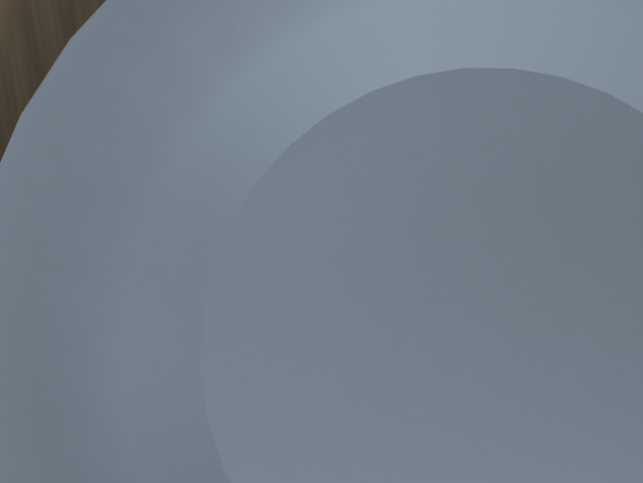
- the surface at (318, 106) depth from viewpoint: 307 mm
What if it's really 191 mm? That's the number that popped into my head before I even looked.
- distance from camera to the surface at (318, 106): 307 mm
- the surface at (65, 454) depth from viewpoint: 284 mm
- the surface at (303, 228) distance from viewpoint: 303 mm
